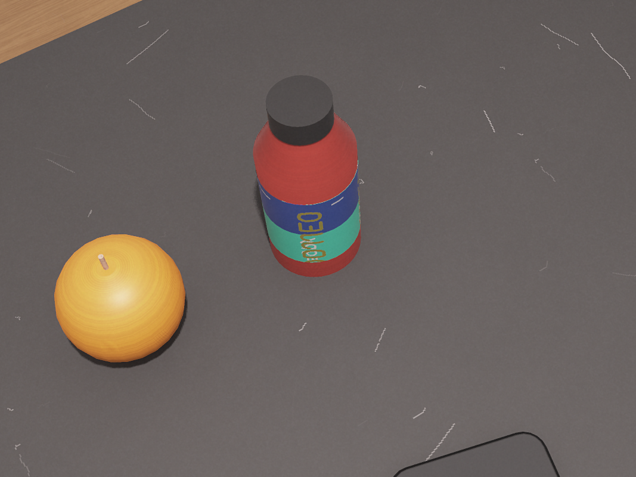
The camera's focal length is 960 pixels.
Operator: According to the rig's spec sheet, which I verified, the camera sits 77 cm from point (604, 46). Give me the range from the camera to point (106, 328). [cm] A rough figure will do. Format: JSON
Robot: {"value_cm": 59}
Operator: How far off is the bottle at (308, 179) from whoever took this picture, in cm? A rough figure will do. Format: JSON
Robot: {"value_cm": 58}
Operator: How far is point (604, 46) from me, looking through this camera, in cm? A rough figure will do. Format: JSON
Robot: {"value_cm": 77}
